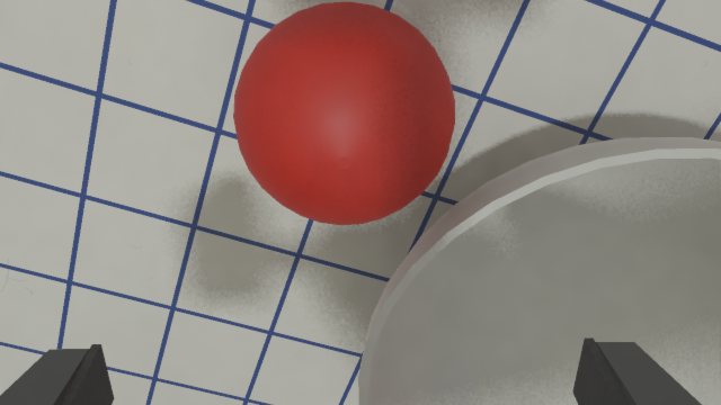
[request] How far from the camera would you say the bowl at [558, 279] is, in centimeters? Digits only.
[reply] 26.1
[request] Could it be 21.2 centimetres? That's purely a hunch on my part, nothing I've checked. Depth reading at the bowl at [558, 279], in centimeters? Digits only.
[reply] 26.1
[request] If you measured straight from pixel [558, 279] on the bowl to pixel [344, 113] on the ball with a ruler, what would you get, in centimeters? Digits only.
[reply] 14.3
